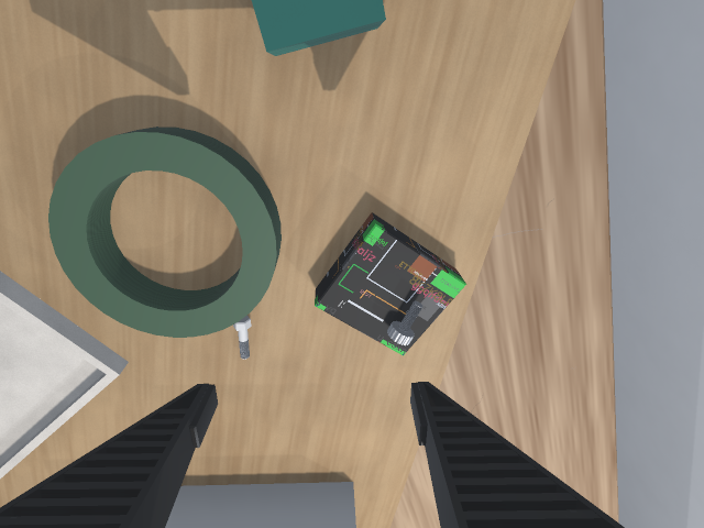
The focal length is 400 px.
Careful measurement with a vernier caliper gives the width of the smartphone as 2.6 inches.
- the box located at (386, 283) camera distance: 9 inches
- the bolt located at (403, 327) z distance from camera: 9 inches
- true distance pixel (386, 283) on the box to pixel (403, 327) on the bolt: 1 inch
